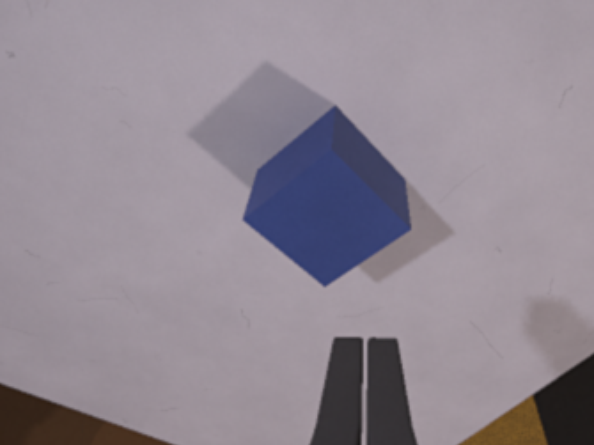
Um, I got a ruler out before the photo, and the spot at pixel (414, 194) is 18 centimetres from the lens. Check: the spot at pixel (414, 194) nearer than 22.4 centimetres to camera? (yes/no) Yes
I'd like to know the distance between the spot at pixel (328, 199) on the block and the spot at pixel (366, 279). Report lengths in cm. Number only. 6.2
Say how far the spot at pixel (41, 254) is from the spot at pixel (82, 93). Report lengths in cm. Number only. 6.9
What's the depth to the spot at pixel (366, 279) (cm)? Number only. 20.4
